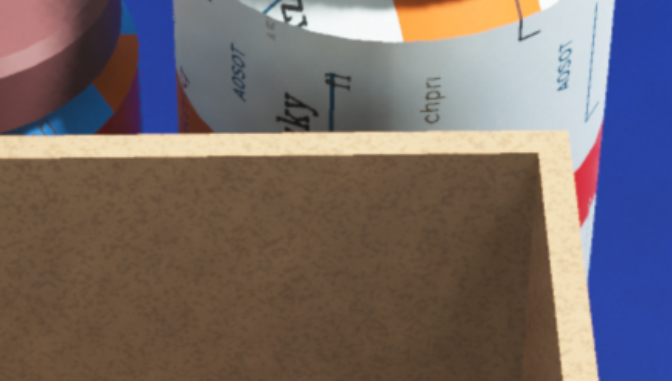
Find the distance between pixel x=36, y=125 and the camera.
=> I'd estimate 0.45 m.
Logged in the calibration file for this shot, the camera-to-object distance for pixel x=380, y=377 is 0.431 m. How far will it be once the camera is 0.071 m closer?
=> It works out to 0.36 m.
